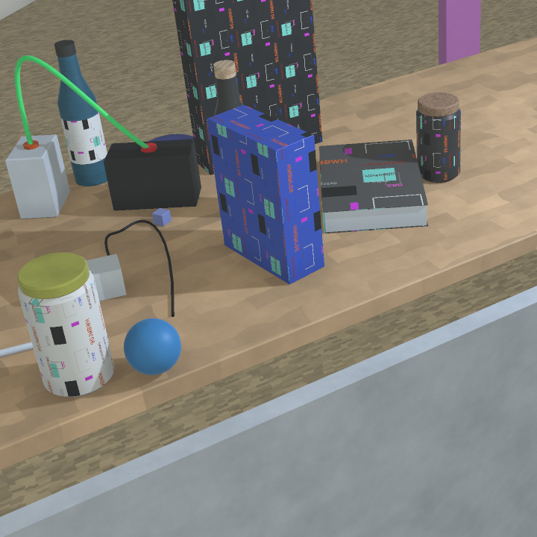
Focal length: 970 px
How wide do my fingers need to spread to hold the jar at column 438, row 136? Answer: Something like 6.7cm.
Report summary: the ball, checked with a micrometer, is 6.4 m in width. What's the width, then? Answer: It looks closer to 6.4cm, so I'd double-check that 6.4 m.
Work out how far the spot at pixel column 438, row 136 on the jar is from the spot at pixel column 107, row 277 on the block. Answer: Around 53.7cm.
